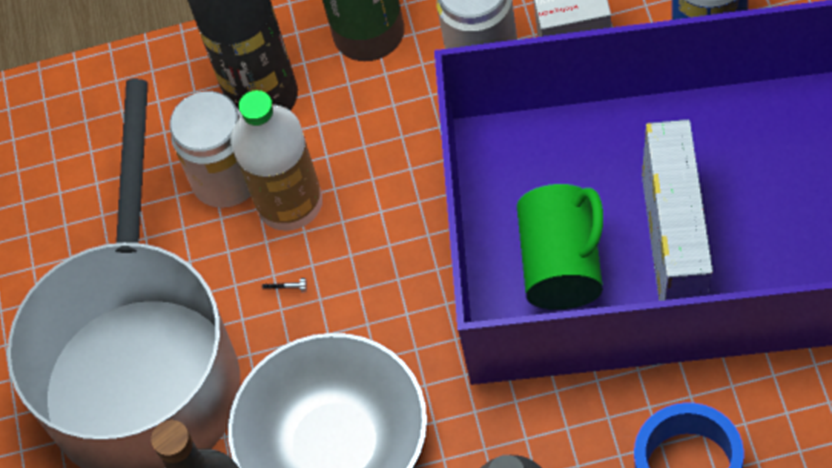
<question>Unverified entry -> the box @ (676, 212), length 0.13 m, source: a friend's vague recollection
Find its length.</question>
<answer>0.17 m.</answer>
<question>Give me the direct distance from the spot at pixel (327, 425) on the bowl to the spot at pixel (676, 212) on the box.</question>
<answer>0.38 m.</answer>
